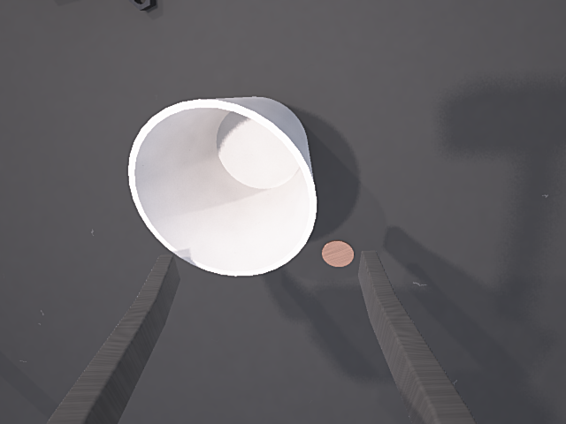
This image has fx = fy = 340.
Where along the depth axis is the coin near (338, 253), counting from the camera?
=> 25.3 cm
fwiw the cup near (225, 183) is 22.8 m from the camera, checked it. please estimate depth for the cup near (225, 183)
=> That 22.8 m doesn't fit this picture. I'd estimate 22.8 cm.
